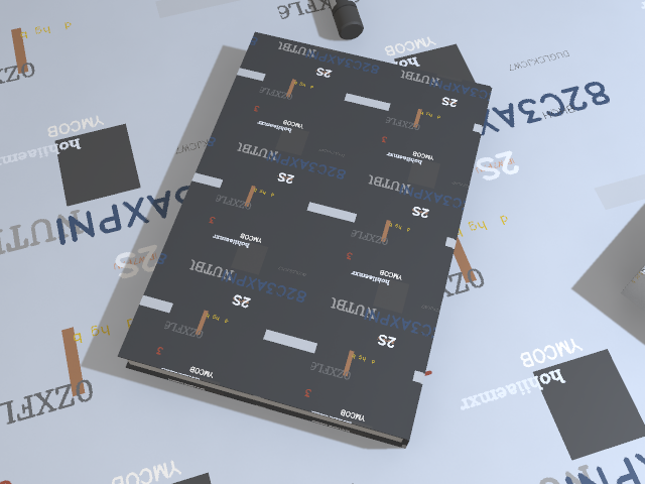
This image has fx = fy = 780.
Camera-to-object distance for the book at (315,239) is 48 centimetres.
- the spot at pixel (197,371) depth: 44.1 centimetres
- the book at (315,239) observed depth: 48 centimetres
